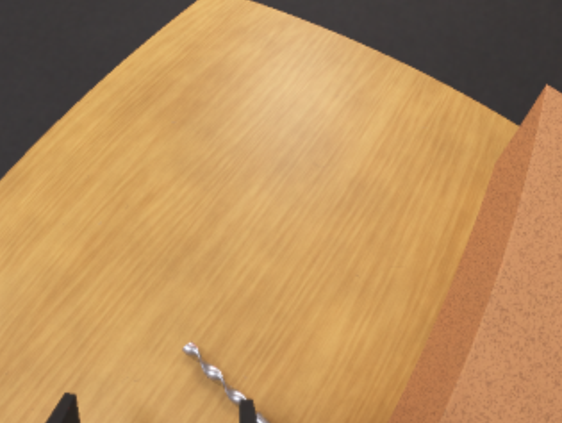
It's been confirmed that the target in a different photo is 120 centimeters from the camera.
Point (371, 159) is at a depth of 27.4 centimeters.
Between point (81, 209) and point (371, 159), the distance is 16.1 centimeters.
